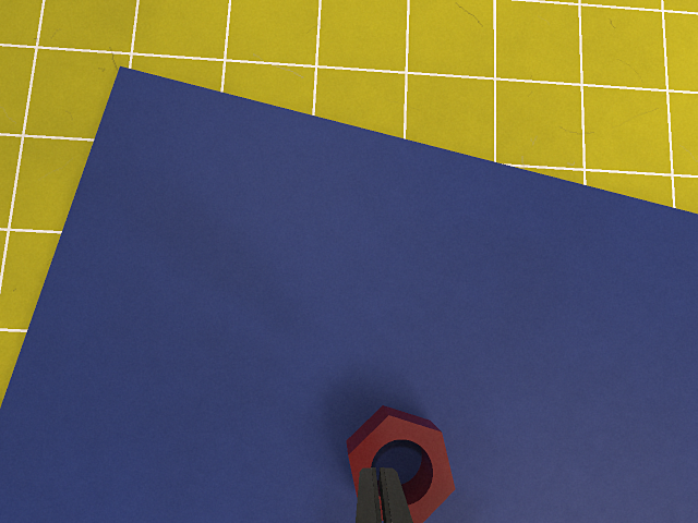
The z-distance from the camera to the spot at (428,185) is 5.4 inches.
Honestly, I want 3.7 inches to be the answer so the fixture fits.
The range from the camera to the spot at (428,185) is 5.4 inches.
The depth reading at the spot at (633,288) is 5.3 inches.
